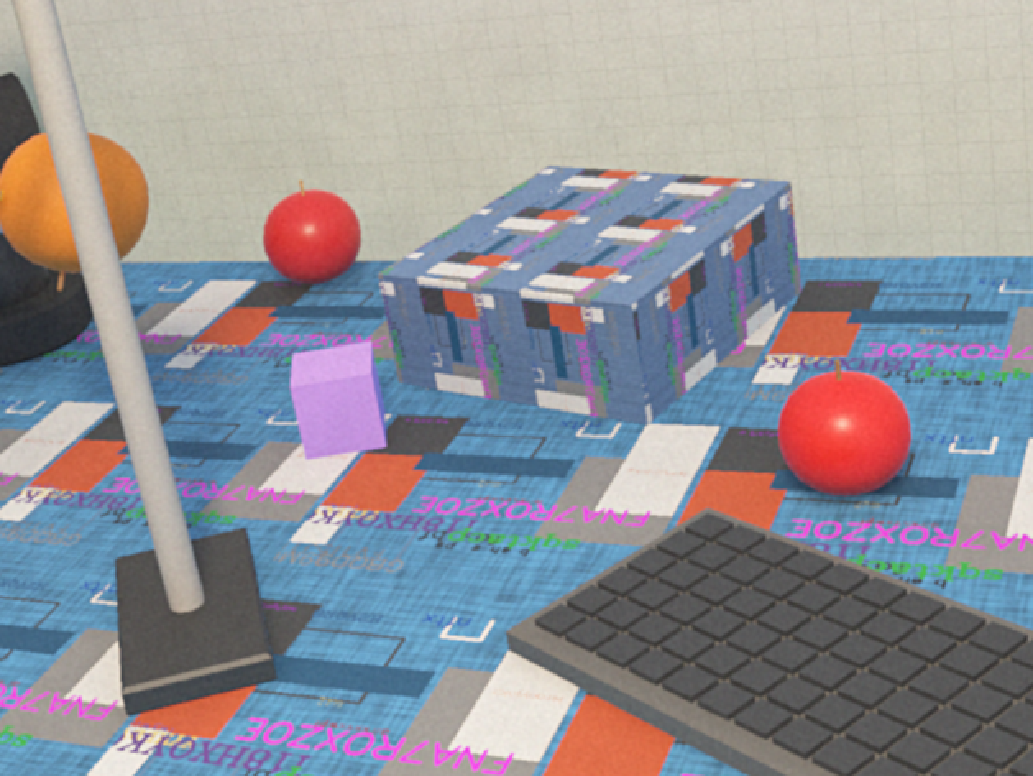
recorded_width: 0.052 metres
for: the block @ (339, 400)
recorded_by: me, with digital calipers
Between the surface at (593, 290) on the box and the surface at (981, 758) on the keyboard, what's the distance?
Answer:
0.41 metres
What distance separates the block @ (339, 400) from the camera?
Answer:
1.081 metres
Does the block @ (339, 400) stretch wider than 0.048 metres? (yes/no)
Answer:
yes
